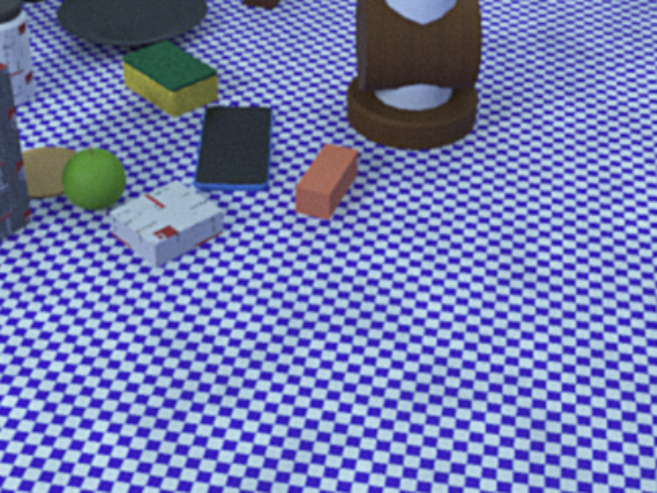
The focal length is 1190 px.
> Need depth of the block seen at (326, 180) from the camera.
Approx. 1.164 m.
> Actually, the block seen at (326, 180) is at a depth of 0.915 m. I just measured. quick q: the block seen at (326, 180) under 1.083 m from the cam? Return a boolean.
True
